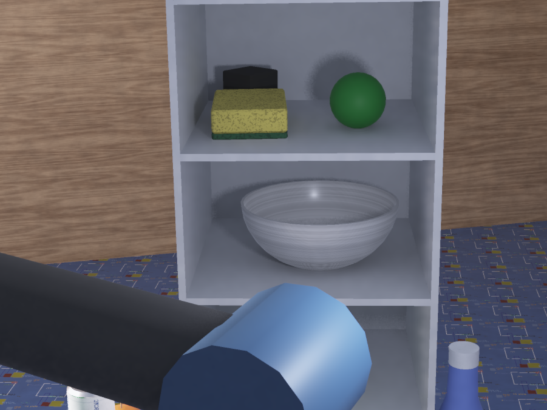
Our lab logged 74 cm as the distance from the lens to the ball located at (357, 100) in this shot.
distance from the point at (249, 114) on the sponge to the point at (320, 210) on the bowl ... 14 cm
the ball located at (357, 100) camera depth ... 74 cm
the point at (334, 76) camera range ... 87 cm
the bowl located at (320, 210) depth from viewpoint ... 85 cm
